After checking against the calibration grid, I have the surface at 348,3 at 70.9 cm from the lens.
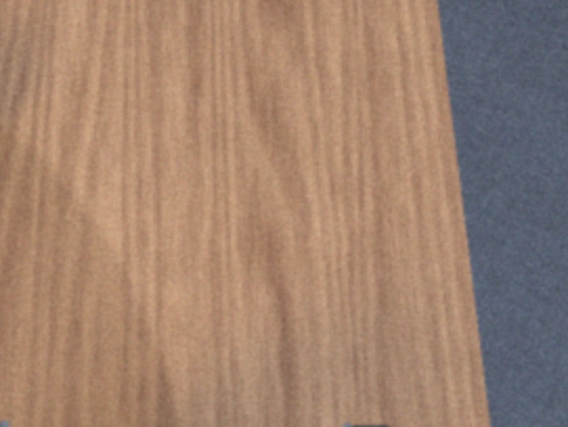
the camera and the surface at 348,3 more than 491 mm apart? Yes.
